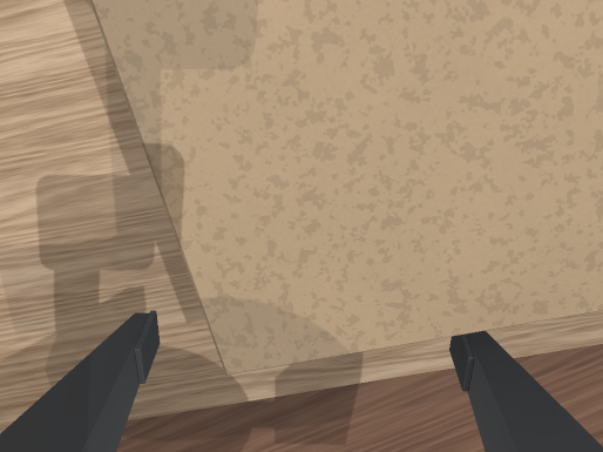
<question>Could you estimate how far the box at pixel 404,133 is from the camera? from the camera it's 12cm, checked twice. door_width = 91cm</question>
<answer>12cm</answer>
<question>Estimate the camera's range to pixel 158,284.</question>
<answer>23.6cm</answer>
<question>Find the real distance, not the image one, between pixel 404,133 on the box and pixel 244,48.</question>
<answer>3.6cm</answer>
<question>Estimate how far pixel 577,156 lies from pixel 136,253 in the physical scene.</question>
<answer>16.4cm</answer>
